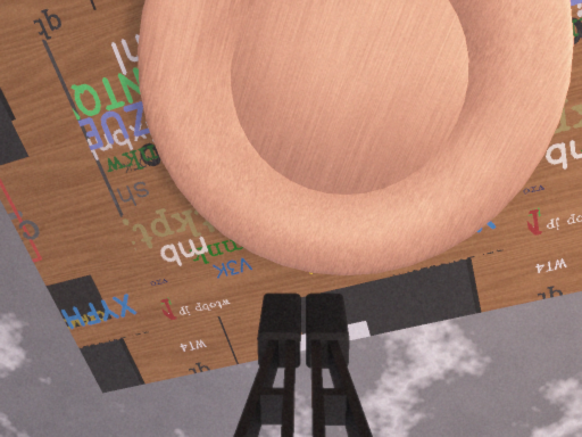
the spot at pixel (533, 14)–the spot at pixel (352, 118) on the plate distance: 11 centimeters.
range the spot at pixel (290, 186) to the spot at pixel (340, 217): 3.8 centimeters.
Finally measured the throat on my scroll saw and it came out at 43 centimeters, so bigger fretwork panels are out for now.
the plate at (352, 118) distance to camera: 29.9 centimeters.
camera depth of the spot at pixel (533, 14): 26.3 centimeters.
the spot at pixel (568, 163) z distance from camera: 30.5 centimeters.
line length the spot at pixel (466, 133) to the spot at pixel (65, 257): 28.1 centimeters.
